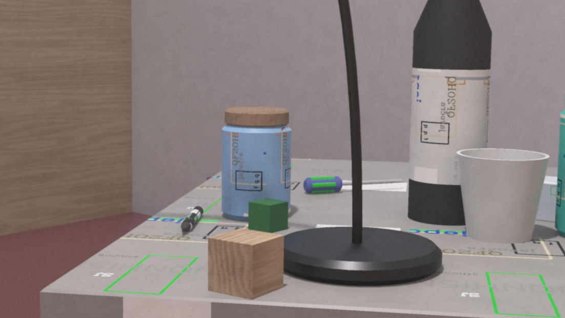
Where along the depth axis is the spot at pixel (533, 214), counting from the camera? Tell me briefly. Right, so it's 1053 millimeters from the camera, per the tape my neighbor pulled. The stated value is 1053 millimeters.
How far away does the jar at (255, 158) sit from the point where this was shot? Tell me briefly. That's 1130 millimeters.
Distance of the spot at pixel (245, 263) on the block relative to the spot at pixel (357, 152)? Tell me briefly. Straight line: 180 millimeters.
